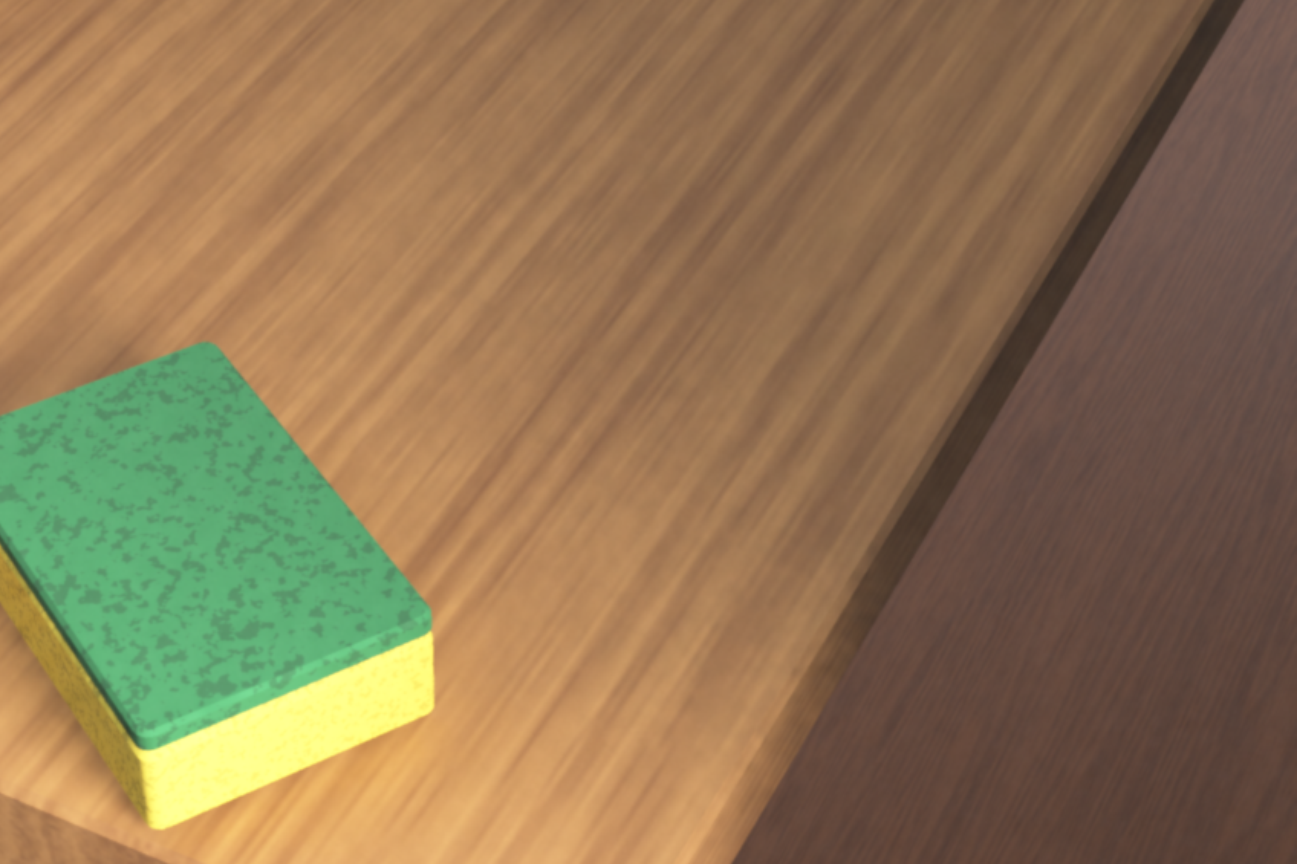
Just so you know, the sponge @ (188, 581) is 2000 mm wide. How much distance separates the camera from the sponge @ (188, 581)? 574 mm
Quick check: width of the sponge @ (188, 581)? I think there's been a mix-up: it looks like 70 mm, not 2000 mm.
